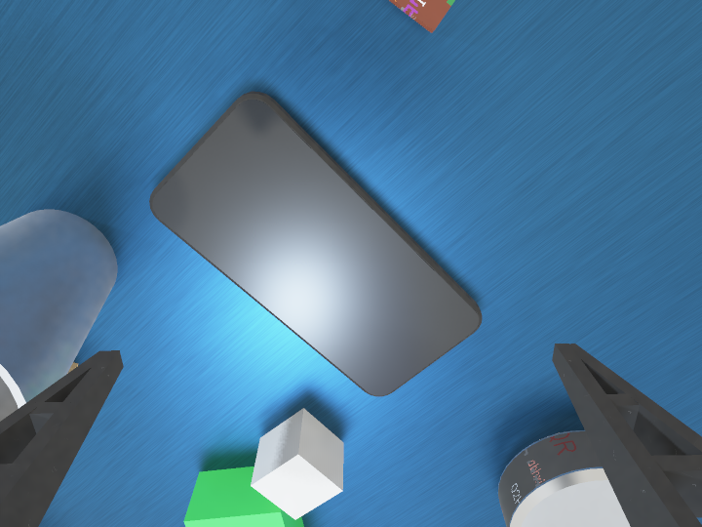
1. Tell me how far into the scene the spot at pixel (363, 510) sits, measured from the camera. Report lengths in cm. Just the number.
34.1
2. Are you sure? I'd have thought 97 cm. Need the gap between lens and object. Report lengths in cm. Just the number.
34.1
